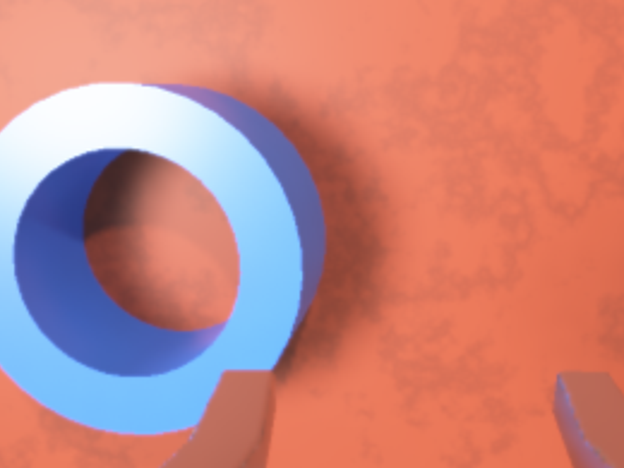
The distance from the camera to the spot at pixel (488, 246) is 27.5 cm.
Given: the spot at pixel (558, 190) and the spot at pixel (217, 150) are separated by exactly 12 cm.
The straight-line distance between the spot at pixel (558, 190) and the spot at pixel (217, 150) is 12 cm.
